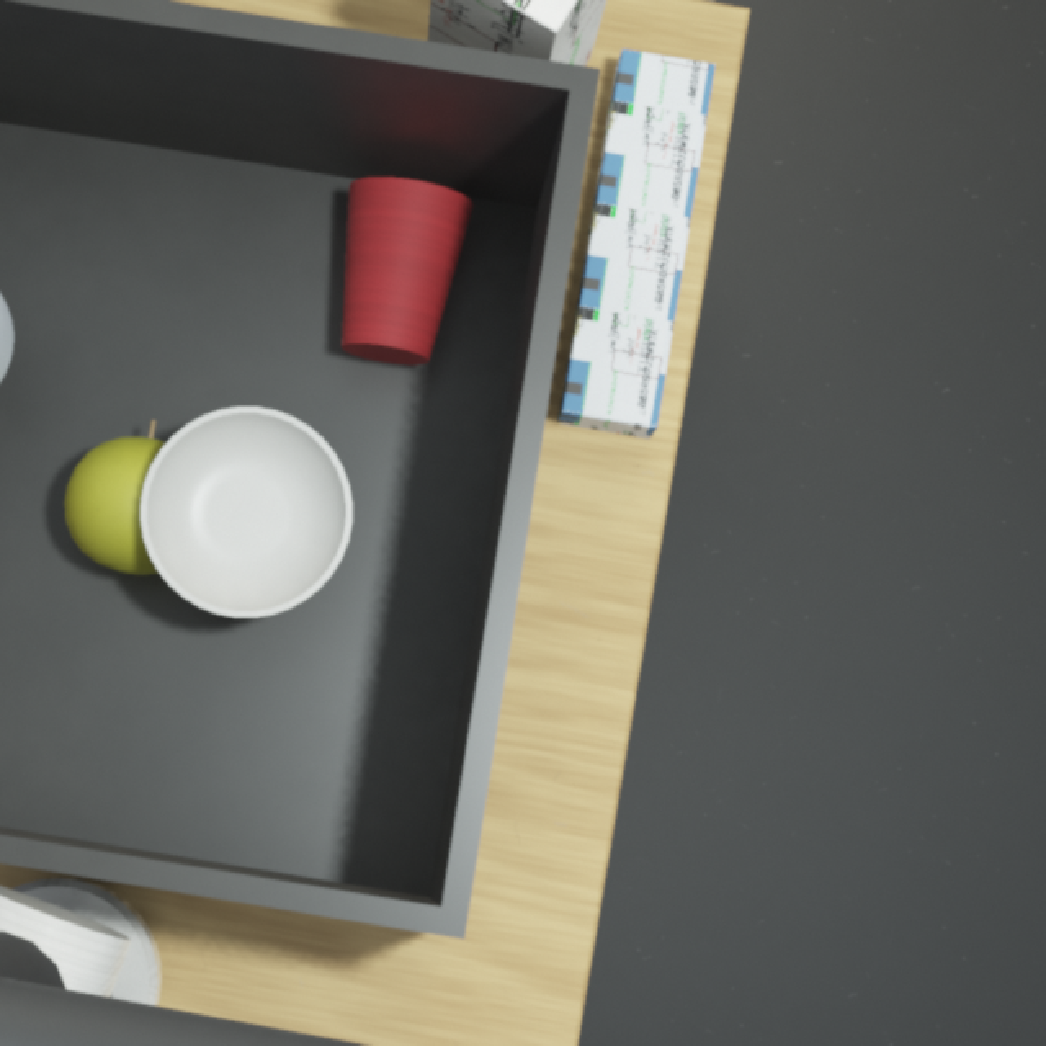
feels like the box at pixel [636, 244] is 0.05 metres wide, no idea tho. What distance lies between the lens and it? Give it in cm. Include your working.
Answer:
Physical span ≈ 5.1 cm
Edges: (589, 236), (684, 252)
Span in the image = √((684 − 589)² + (252 − 236)²) = 96 px
Focal length ≈ 2530 px
Distance = focal length × physical span / span in the image = 2530 × 5.1 / 96 = 134.4 cm
